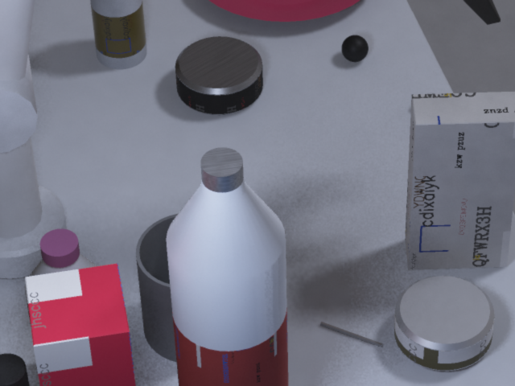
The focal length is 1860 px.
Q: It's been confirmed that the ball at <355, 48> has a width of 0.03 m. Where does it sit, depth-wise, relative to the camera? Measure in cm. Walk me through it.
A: Physical span ~ 3.0 cm, as given
Opposite edges: (341, 48), (368, 48)
Span in pixels = 368 - 341 = 27 px
Distance = focal length * physical span / span in pixels = 1860 * 3.0 / 27 = 206.7 cm
